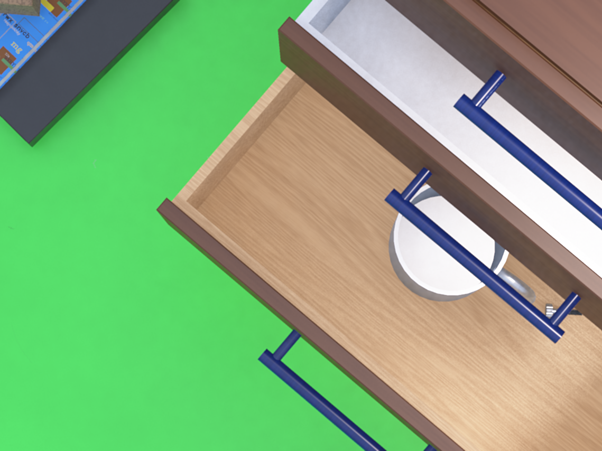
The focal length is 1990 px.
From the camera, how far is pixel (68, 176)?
173 centimeters.

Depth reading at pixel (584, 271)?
131 centimeters.

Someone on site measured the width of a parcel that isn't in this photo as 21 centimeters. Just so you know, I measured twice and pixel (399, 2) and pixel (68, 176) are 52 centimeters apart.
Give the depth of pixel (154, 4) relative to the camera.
169 centimeters.

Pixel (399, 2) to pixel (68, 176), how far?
52 centimeters.

